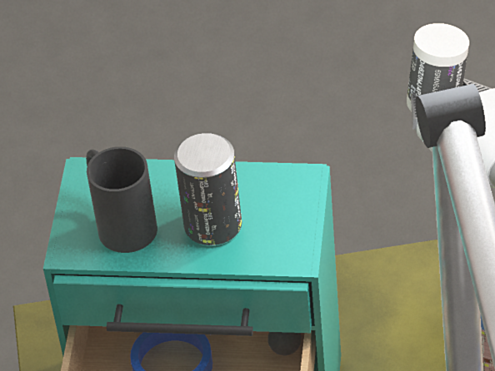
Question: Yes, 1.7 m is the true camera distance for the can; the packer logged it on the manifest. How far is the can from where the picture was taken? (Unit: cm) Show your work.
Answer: Depth = 170.0 cm (as stated)
Answer: 170.0 cm
